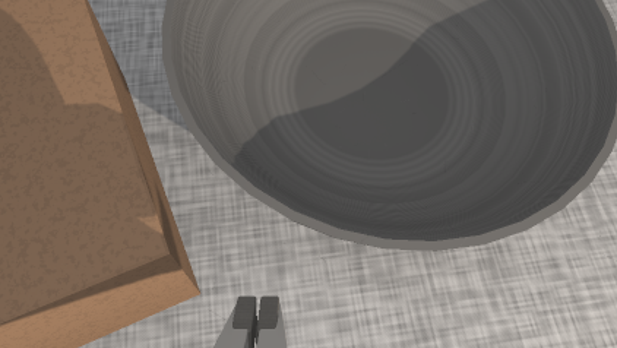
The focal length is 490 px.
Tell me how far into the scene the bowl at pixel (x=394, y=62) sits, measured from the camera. 23.1 centimeters
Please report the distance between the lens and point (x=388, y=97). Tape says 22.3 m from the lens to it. It looks closer to 22.3 centimeters, so I'd double-check that 22.3 m.
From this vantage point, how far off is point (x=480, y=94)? 22.4 centimeters
